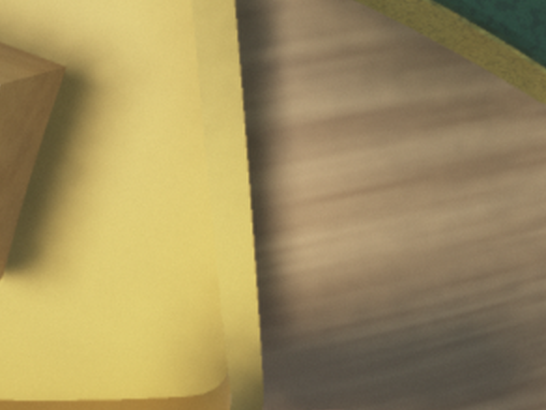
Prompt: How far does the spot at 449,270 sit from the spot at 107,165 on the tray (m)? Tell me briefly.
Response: Roughly 0.082 metres.

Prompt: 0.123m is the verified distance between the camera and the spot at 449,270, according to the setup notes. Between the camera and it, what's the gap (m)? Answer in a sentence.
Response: The depth is 0.123 metres.

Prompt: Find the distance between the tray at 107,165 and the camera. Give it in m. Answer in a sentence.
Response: The camera is 0.105 metres from the tray at 107,165.

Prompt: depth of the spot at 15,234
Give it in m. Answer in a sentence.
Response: The depth is 0.107 metres.

